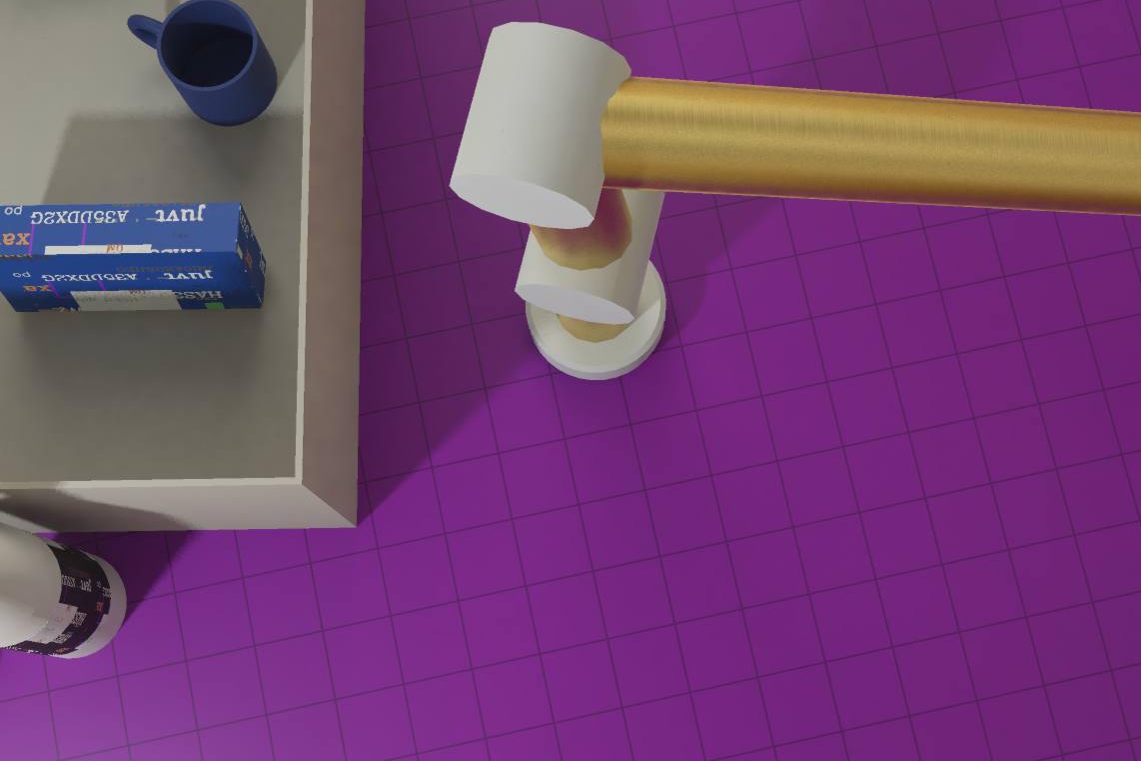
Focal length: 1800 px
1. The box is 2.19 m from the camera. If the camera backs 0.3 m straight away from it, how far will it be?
2.49 m
